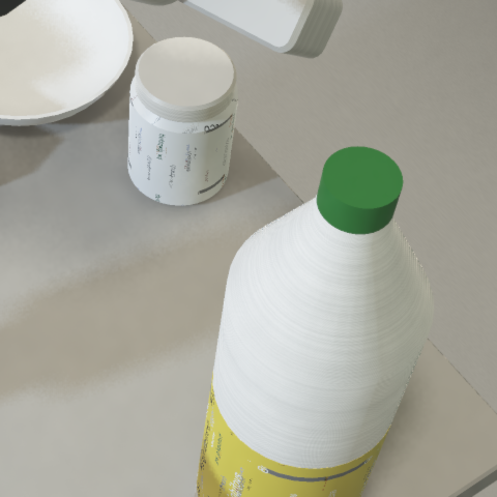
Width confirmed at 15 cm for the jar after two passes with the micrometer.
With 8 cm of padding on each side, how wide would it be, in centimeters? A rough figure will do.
31 cm

